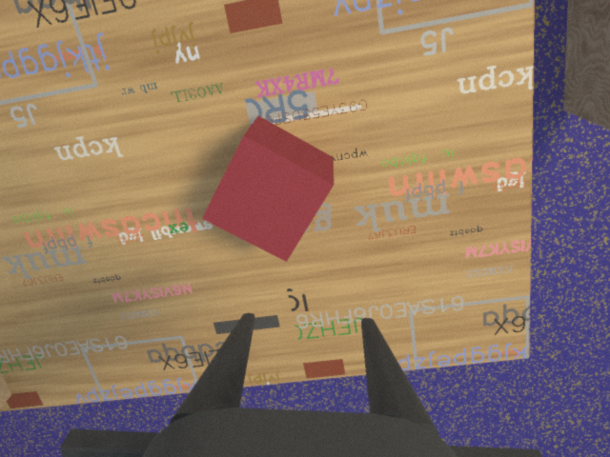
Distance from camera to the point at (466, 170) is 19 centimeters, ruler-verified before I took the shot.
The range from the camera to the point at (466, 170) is 19 centimeters.
